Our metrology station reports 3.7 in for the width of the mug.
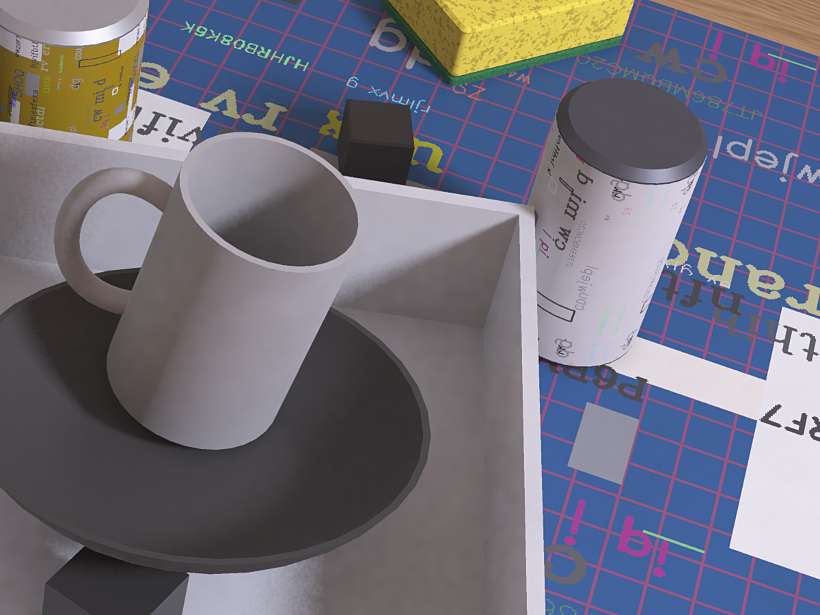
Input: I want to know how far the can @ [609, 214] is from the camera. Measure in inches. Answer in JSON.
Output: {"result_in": 29.8}
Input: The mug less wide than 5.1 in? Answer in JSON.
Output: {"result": true}
